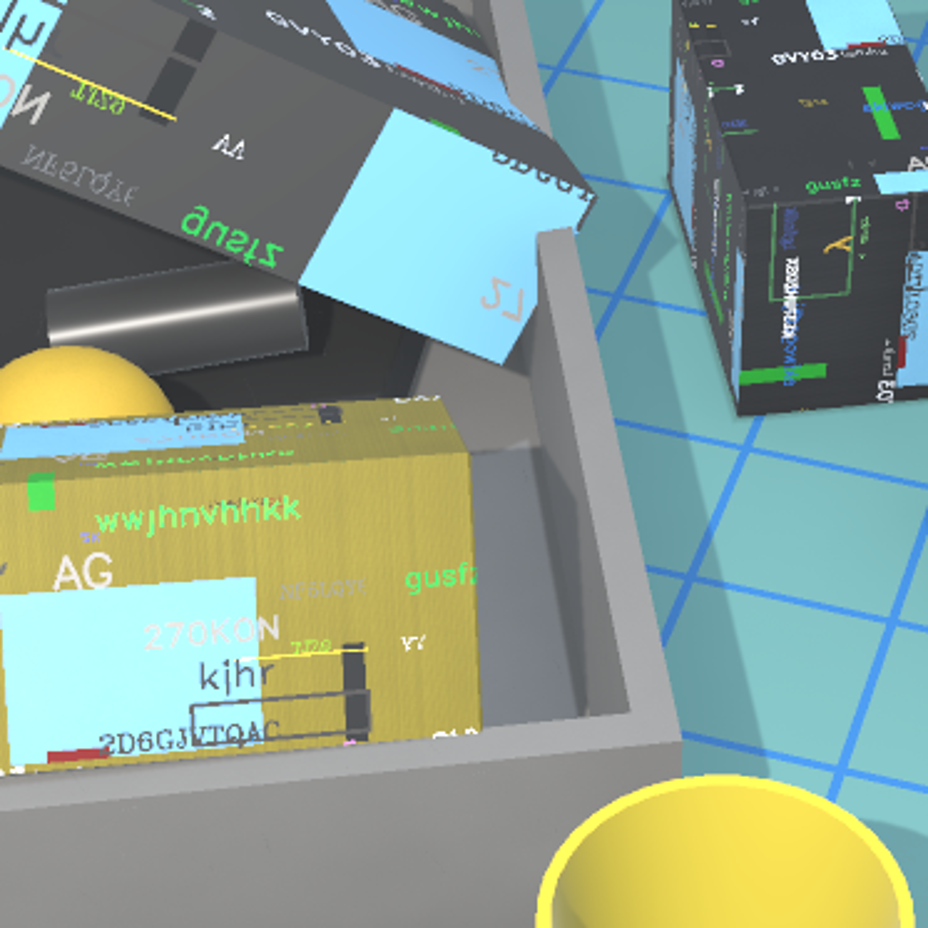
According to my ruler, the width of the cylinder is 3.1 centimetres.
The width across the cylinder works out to 3.1 centimetres.
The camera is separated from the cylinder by 95.3 centimetres.
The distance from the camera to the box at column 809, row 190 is 98 centimetres.
